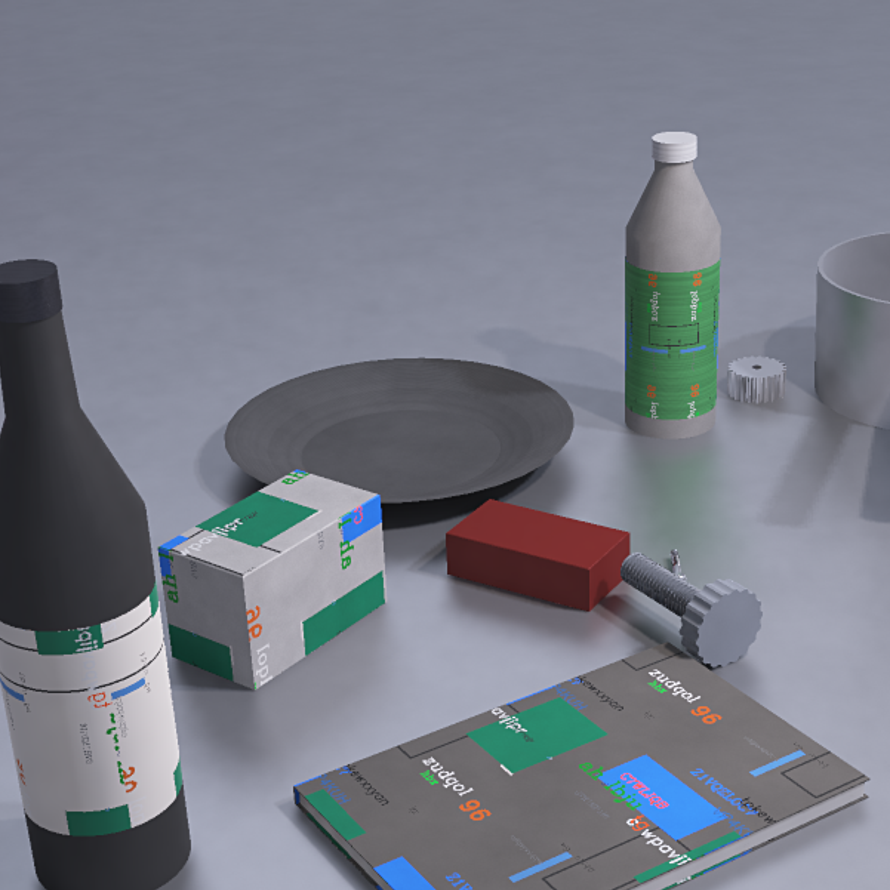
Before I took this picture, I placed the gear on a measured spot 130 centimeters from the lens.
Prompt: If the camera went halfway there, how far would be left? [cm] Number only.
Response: 65

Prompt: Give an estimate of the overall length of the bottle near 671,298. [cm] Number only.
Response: 20.8

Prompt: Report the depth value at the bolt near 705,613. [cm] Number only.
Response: 97.1

